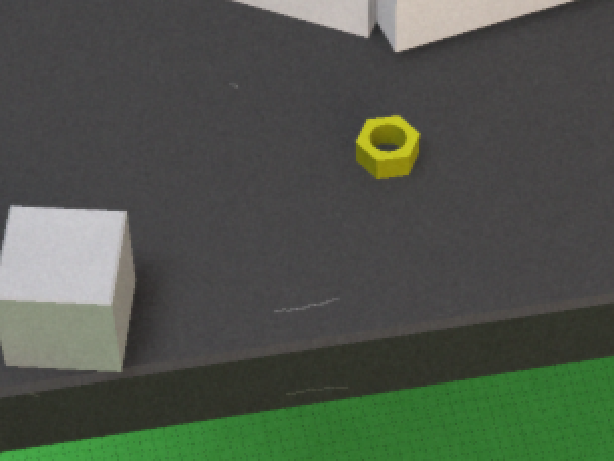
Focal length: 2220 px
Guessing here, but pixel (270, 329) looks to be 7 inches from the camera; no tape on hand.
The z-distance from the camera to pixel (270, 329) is 24 inches.
